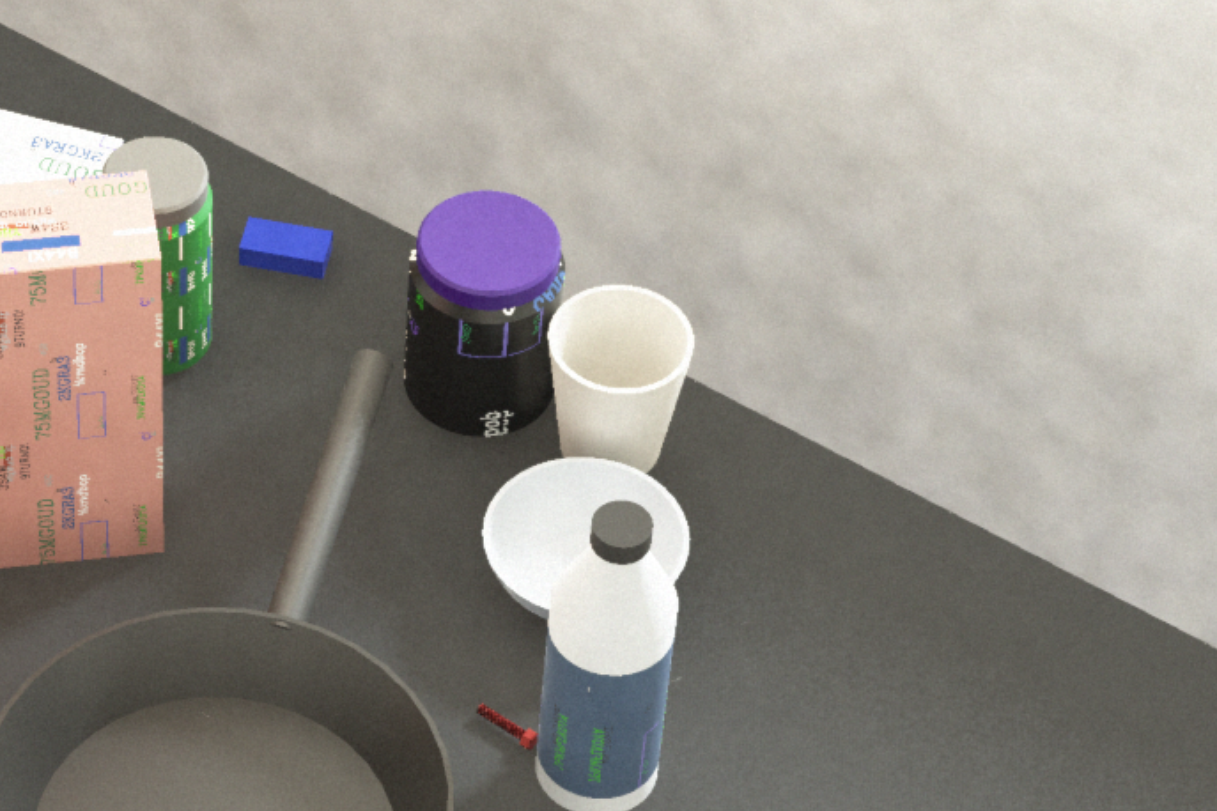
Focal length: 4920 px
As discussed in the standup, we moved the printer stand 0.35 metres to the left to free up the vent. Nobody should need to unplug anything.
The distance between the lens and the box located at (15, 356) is 2.48 metres.
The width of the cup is 0.07 metres.
